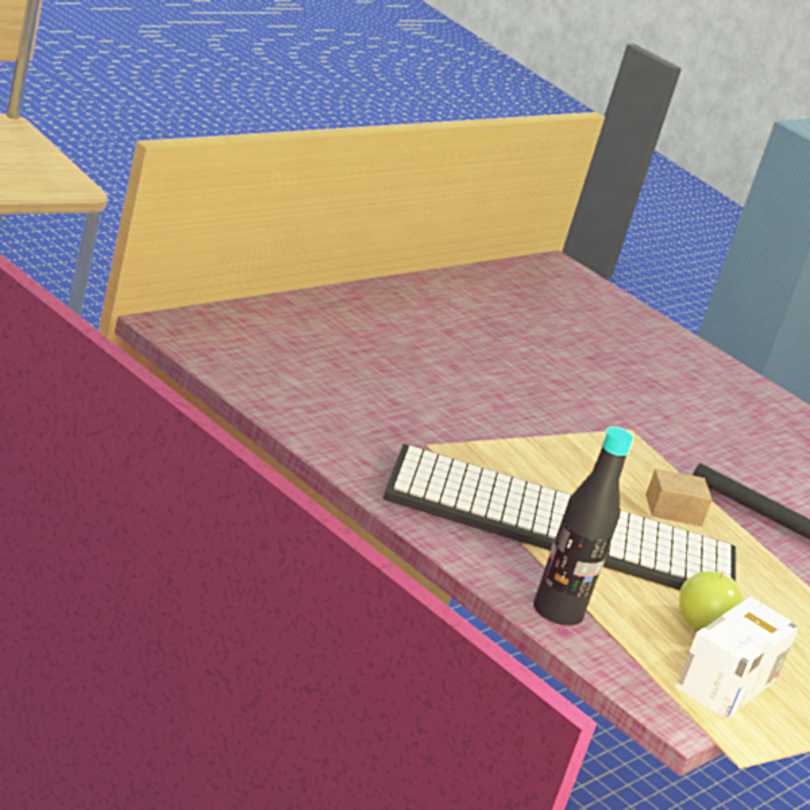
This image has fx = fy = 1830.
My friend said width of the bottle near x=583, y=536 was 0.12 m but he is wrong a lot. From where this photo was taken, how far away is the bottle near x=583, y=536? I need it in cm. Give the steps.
True size: about 5.7 cm
Edge pixels: (563, 517), (613, 534)
Size in pixels = sqrt((613 - 563)^2 + (534 - 517)^2) = 53 px
Depth = focal length * true size / size in pixels = 1830 * 5.7 / 53 = 196.8 cm
